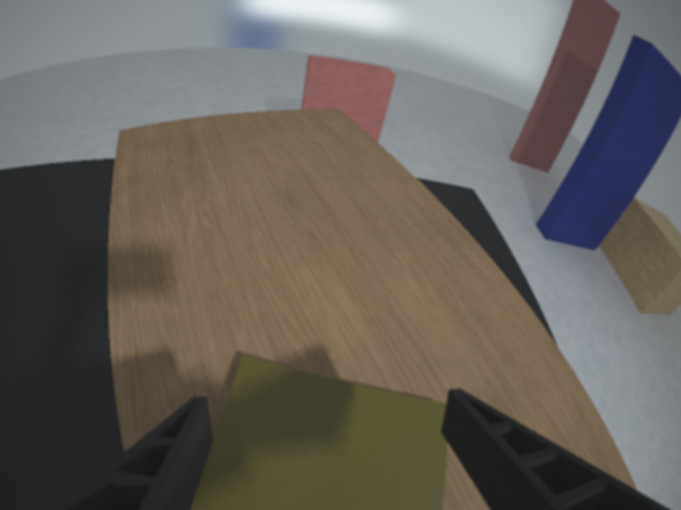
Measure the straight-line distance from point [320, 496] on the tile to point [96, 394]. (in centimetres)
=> 11 cm
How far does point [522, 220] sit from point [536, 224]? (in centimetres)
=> 10 cm
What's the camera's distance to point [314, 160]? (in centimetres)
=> 29.3 cm
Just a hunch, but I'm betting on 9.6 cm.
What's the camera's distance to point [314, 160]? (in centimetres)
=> 29.3 cm
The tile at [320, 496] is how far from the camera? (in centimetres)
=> 10.6 cm
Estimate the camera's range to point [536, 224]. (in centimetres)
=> 177.2 cm
